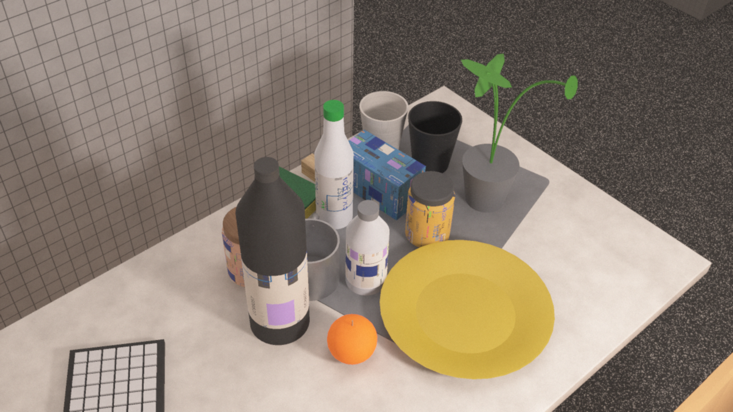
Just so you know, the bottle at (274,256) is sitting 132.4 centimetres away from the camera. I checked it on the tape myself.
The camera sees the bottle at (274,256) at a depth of 132.4 centimetres.
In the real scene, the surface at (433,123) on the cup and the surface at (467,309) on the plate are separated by 46.7 centimetres, point to point.
